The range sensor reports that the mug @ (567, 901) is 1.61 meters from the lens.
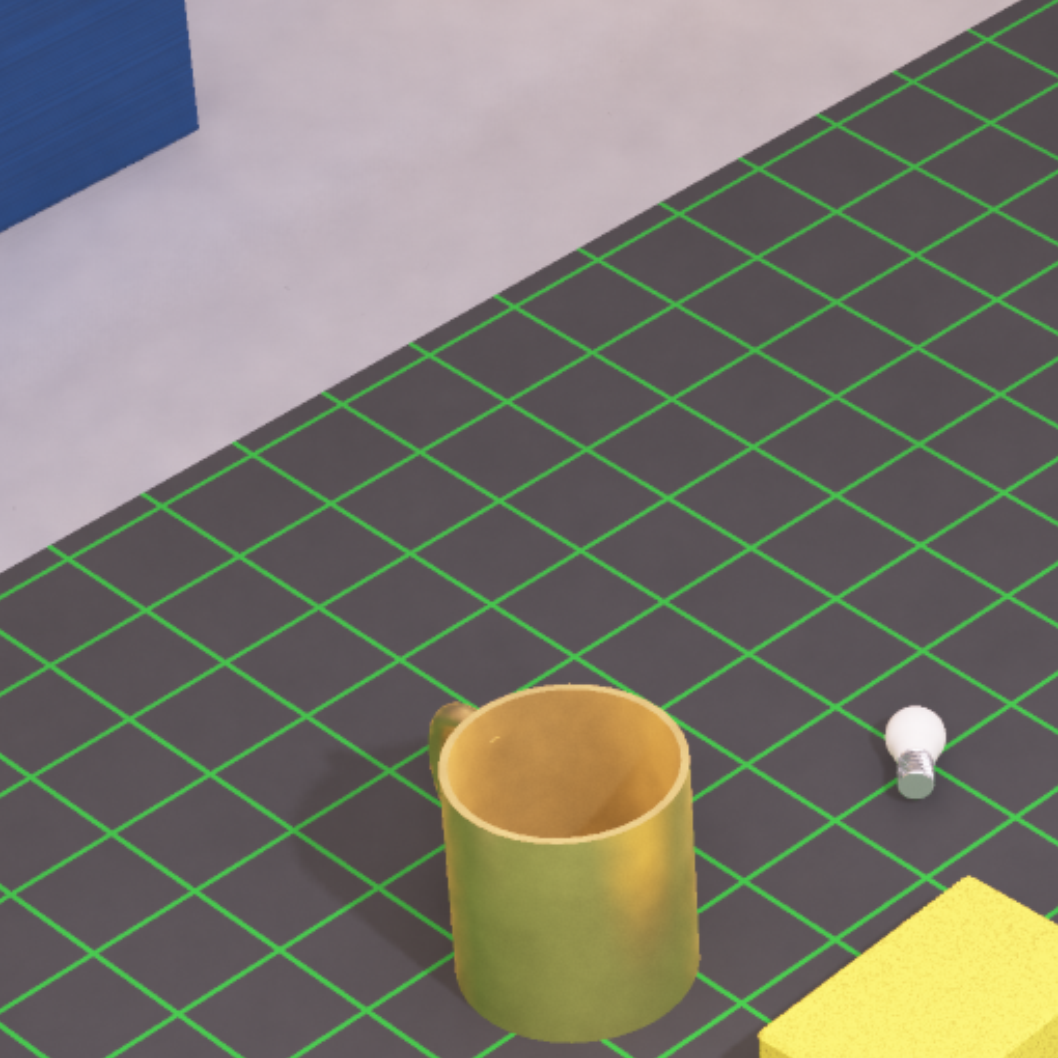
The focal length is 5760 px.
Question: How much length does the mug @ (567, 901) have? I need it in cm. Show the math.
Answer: Distance from the camera ≈ 161.0 cm (given)
Endpoints: (550, 685), (594, 1039)
Size in the image = √((594 - 550)² + (1039 - 685)²) = 357 px
Real size = distance from the camera · size in the image / focal length = 161.0 · 357 / 5760 = 10.0 cm
